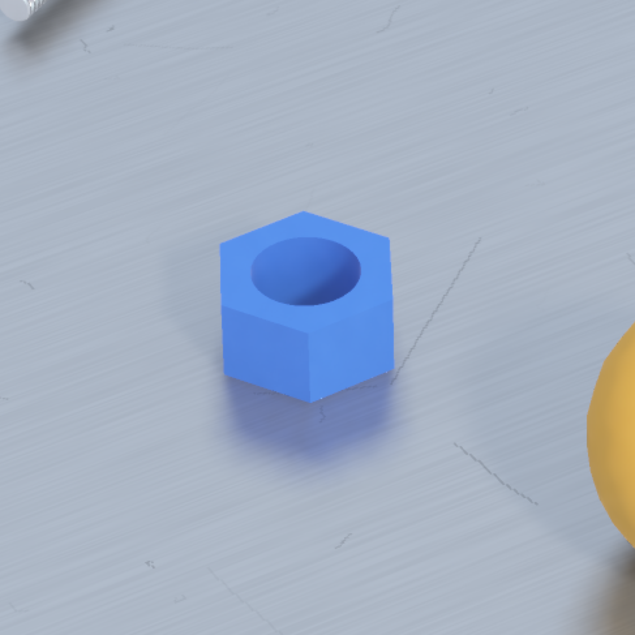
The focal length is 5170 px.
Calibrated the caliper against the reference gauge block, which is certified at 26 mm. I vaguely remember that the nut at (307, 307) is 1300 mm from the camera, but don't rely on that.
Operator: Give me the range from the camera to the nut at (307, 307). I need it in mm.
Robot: 1152 mm
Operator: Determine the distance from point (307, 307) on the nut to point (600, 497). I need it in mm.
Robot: 92 mm
